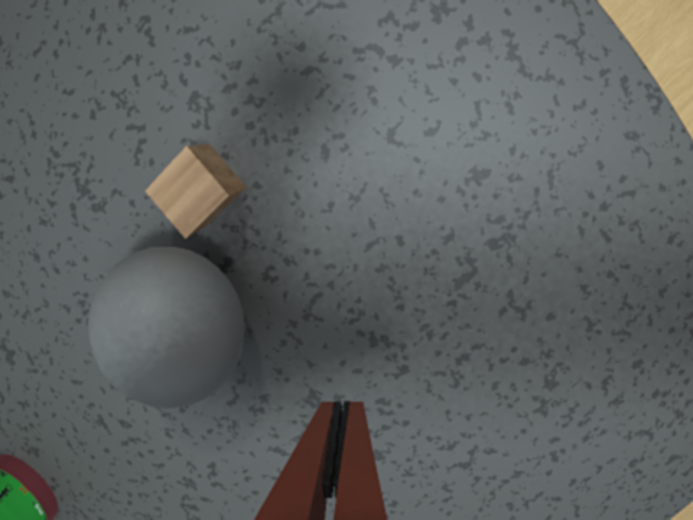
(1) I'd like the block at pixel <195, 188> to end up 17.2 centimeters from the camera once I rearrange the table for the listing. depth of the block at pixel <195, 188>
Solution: around 14.9 centimeters
